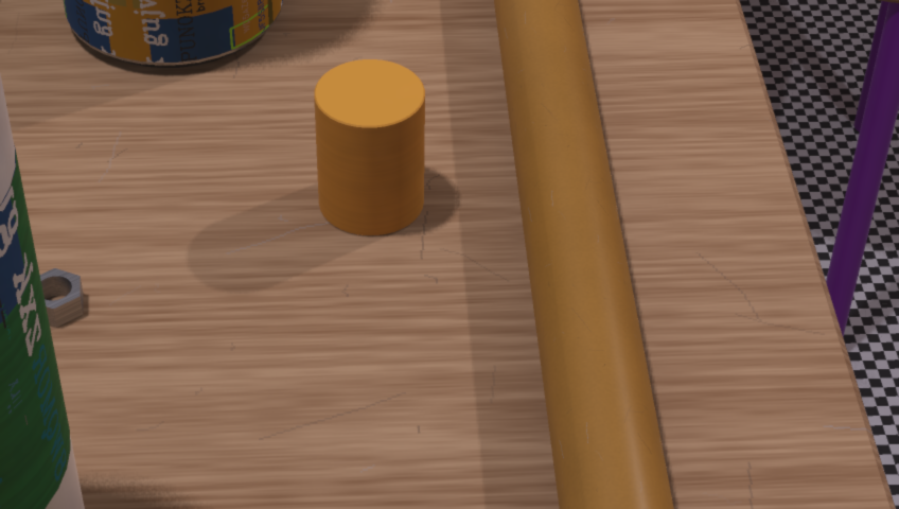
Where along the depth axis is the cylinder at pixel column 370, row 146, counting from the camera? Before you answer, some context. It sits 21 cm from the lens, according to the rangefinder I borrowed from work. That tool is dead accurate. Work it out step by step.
Distance ≈ 21.0 cm (your figure)
There's nothing to calculate: the depth is 21.0 cm.
